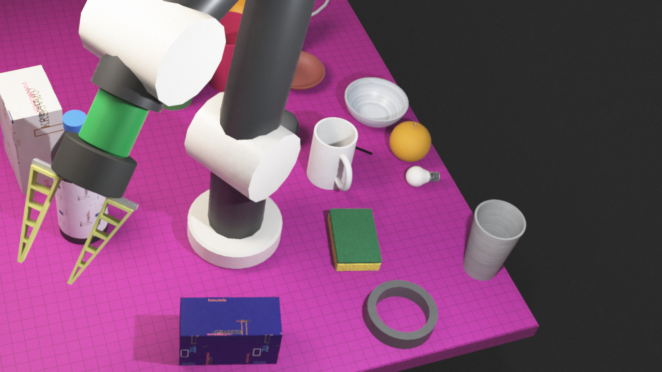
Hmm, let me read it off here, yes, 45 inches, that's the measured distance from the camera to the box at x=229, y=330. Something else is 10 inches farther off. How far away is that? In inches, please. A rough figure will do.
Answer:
55
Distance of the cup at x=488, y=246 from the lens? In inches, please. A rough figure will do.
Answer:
50
